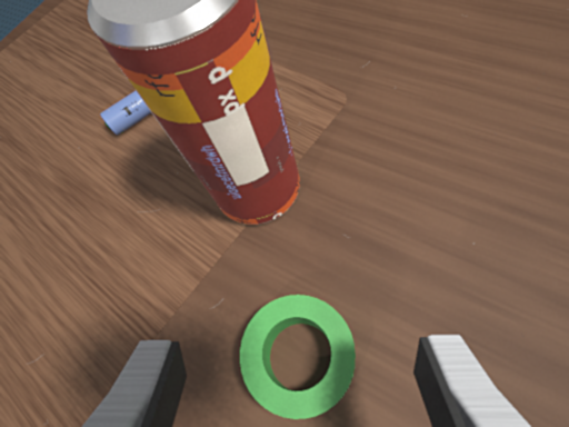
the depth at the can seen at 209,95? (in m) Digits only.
0.125

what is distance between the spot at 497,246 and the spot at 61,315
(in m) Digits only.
0.246

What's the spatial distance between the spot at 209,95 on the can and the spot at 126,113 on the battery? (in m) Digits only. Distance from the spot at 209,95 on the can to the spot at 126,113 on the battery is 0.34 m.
0.34

